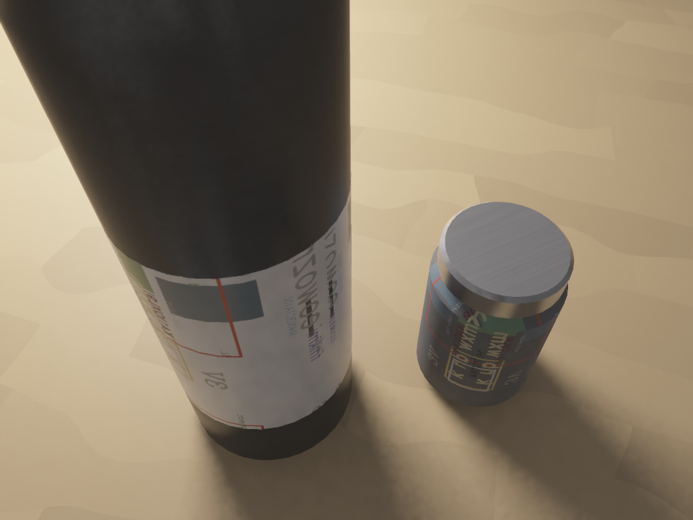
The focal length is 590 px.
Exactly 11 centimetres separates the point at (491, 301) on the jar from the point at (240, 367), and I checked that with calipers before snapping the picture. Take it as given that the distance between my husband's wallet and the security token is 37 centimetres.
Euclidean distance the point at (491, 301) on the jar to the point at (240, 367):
11 centimetres
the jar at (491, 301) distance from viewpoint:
25 centimetres
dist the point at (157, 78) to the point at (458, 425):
26 centimetres
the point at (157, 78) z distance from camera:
13 centimetres
